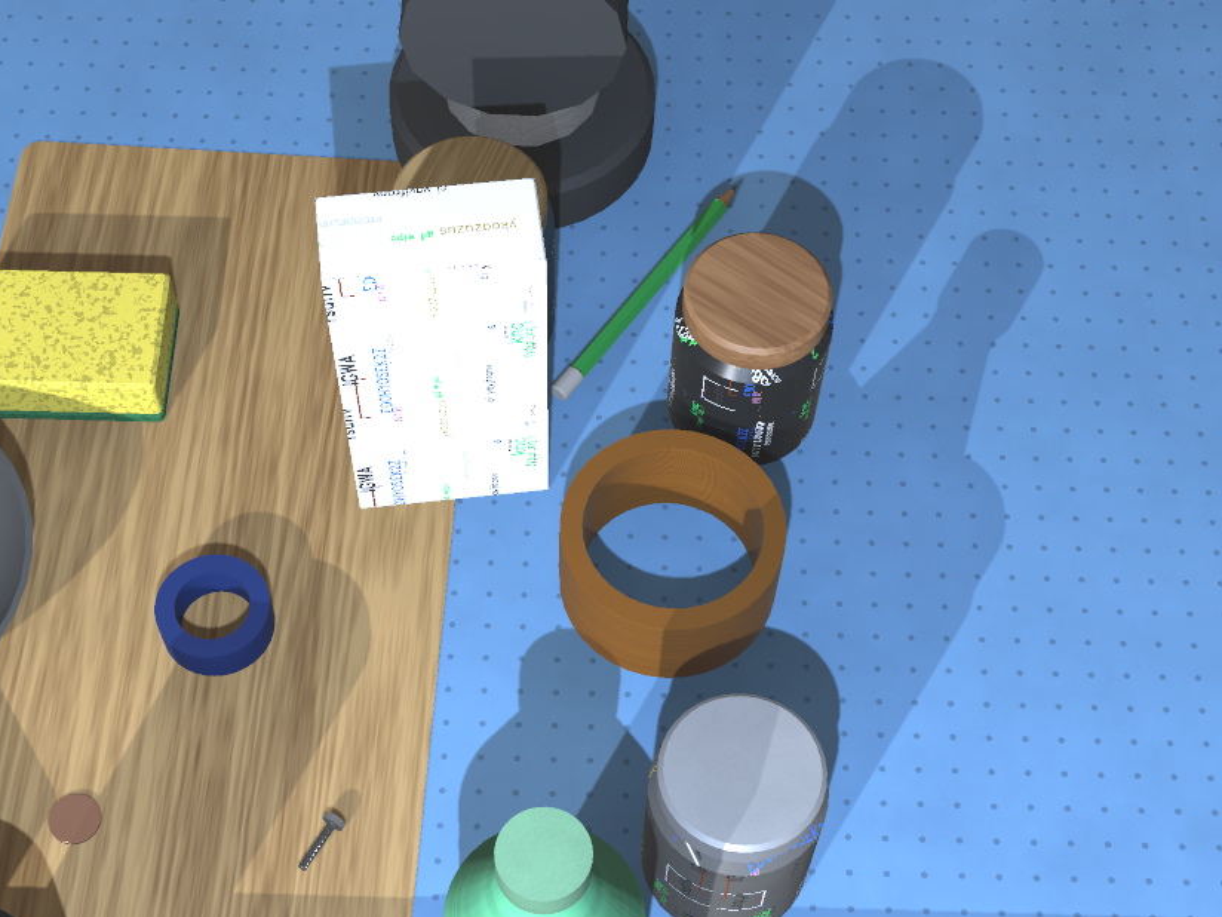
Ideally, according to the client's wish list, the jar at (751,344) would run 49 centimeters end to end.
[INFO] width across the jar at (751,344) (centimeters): 6.5
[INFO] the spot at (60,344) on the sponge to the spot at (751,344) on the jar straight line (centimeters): 31.1
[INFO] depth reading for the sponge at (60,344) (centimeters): 91.9
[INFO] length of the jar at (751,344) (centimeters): 9.3
